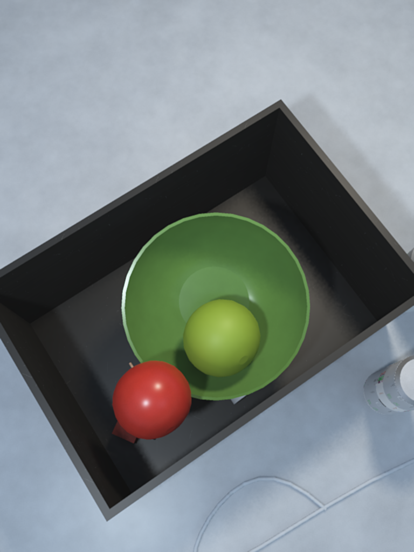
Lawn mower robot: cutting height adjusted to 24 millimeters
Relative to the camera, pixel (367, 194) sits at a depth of 792 millimeters.
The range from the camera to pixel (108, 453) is 696 millimeters.
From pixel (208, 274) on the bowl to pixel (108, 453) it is 247 millimeters.
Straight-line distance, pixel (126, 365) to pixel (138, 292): 138 millimeters.
